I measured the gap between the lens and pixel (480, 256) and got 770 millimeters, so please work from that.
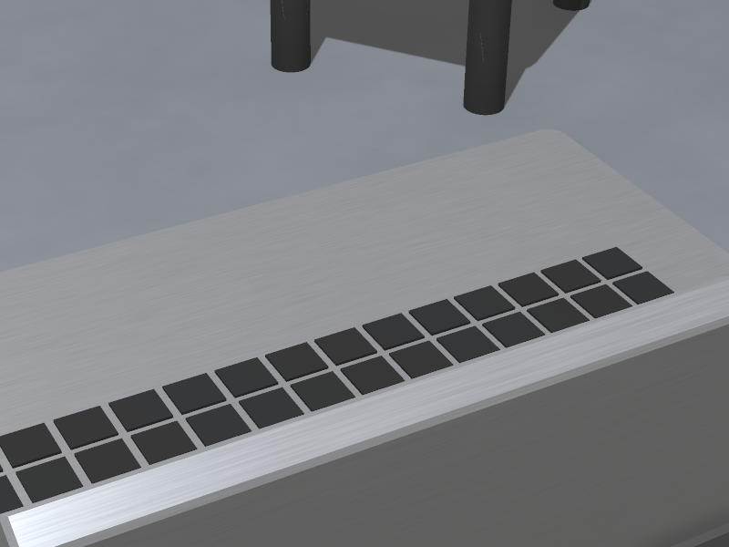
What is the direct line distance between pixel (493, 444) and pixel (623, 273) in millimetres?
432 millimeters

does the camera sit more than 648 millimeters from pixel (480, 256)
yes

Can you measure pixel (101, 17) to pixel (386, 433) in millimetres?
778 millimeters

